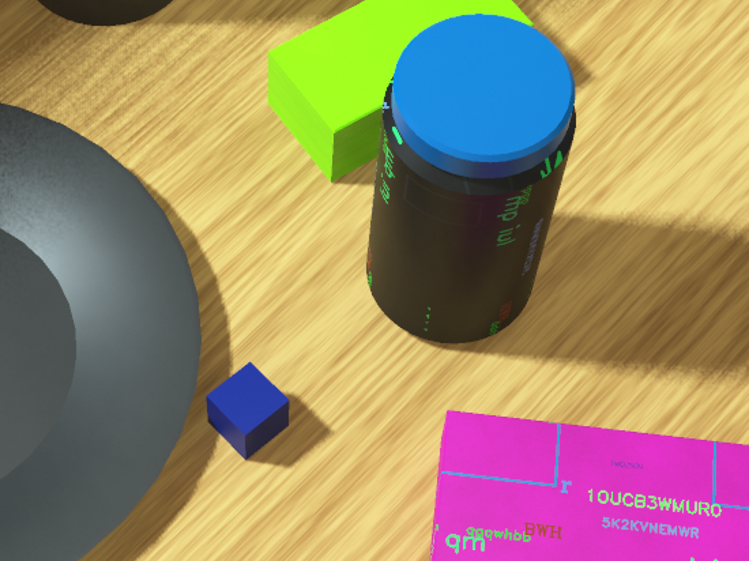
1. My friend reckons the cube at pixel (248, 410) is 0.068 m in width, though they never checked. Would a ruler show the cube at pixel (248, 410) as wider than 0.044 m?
no
